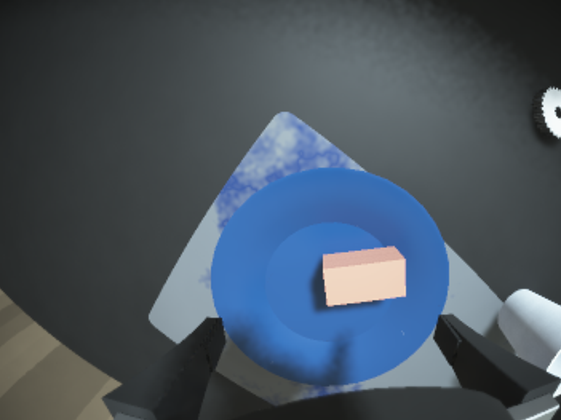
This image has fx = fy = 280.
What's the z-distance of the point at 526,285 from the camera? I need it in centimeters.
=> about 18.1 cm
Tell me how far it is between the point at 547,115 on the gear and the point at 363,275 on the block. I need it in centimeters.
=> about 20.2 cm
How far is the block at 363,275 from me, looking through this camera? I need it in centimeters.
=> about 16.6 cm
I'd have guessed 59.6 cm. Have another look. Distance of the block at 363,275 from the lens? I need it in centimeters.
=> about 16.6 cm
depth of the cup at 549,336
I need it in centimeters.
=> about 11.7 cm
